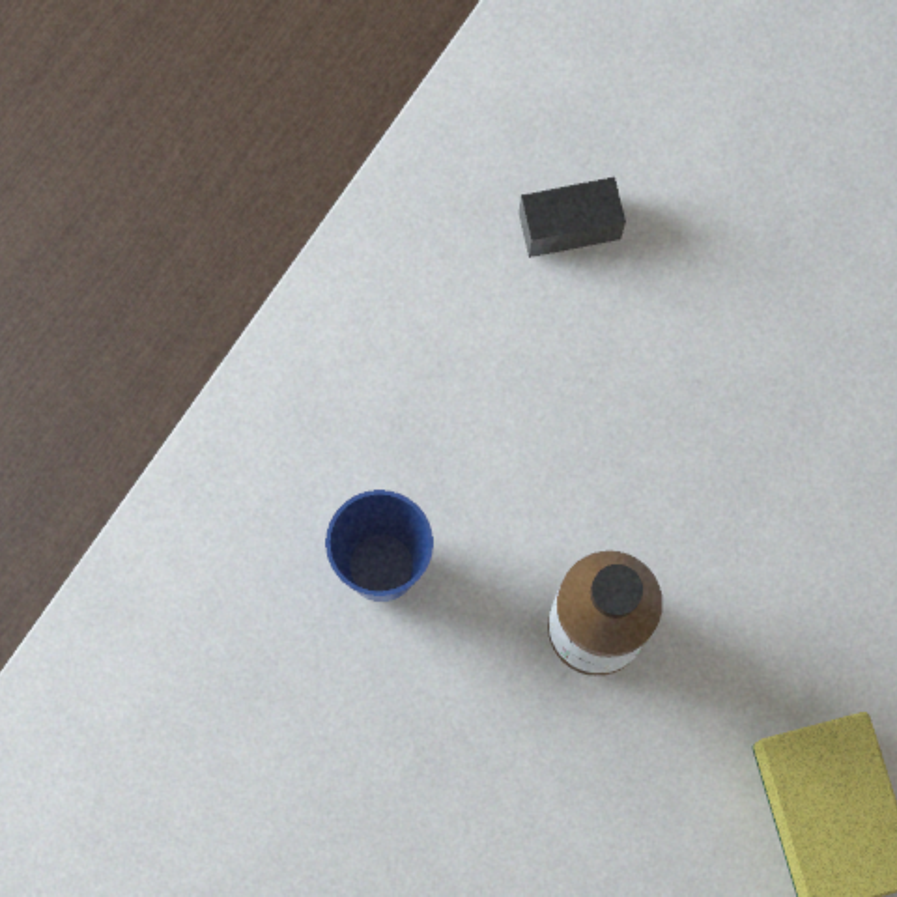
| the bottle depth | 1.25 m |
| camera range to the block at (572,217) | 1.42 m |
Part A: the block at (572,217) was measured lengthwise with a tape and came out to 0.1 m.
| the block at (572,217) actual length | 0.1 m |
